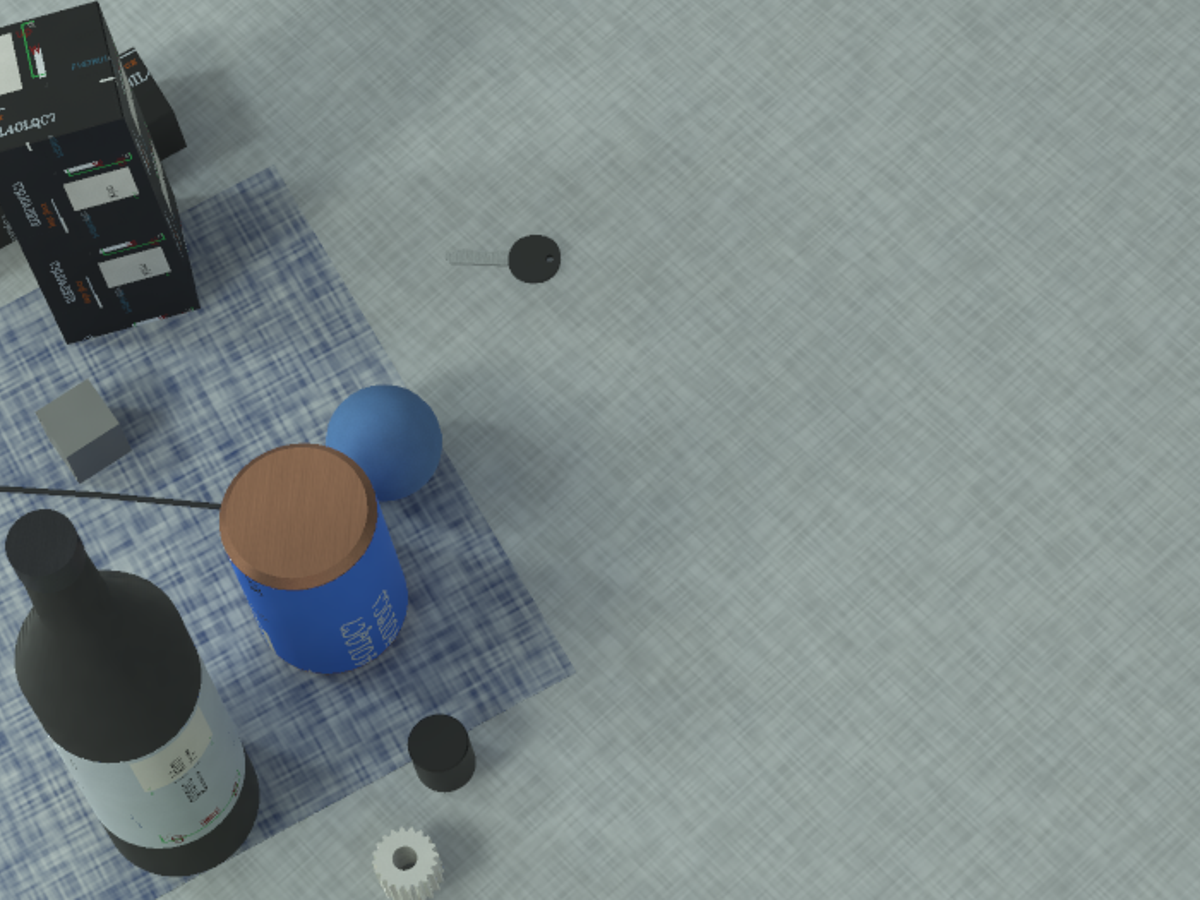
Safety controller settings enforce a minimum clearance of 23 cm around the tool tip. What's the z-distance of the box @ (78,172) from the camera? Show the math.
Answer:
Real span ≈ 7.9 cm
Endpoints: (0, 204), (153, 144)
Apparent span = √((153 − 0)² + (204 − 144)²) = 164 px
Focal length ≈ 3800 px
Distance = focal length × real span / apparent span = 3800 × 7.9 / 164 = 183.0 cm
